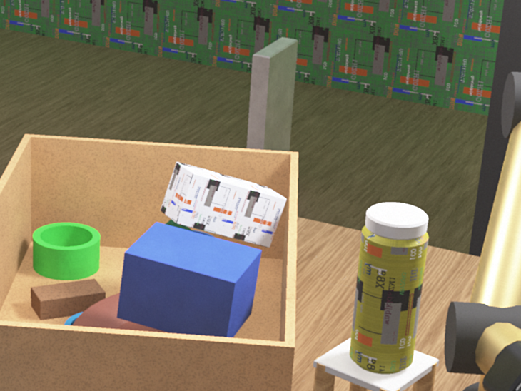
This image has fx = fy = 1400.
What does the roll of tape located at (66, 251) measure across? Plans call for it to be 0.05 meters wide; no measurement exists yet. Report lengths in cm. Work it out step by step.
Distance from the camera ≈ 199.9 cm
Endpoints: (33, 251), (99, 251)
Size in pixels = 99 − 33 = 66 px
True size = distance from the camera × size in pixels ÷ focal length = 199.9 × 66 ÷ 1400 = 9.4 cm
